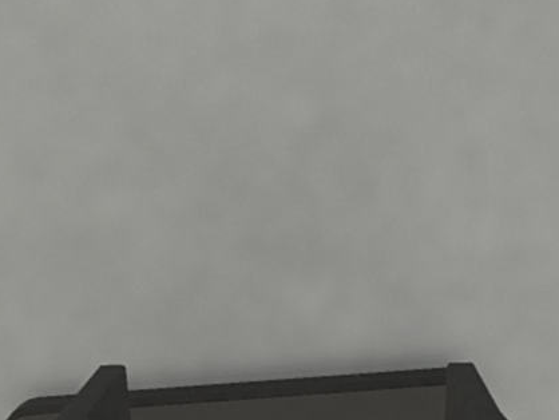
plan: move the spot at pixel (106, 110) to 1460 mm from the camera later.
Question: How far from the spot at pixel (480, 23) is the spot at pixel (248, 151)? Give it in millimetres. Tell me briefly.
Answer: About 70 mm apart.

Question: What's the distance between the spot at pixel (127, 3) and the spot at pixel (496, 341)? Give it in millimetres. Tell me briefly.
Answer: Estimated: 138 mm.

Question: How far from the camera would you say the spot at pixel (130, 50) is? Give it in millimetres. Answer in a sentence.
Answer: I'd say 151 mm.

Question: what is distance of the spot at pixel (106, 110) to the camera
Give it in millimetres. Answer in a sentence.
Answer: I'd say 155 mm.

